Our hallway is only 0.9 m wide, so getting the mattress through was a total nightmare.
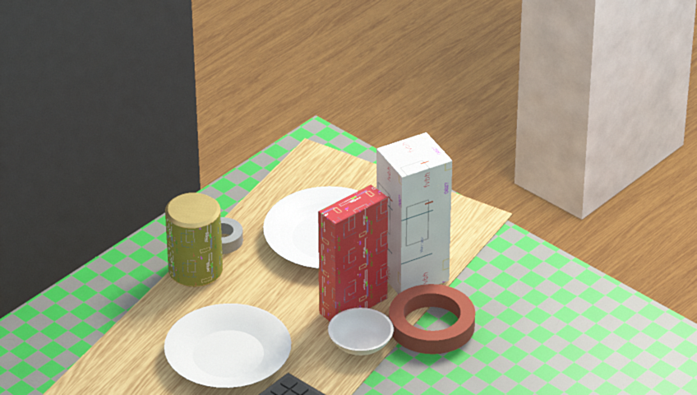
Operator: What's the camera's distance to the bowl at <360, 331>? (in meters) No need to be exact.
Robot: around 3.6 m
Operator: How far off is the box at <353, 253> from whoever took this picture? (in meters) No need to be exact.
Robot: around 3.6 m
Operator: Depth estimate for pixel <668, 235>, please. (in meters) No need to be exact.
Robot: around 5 m
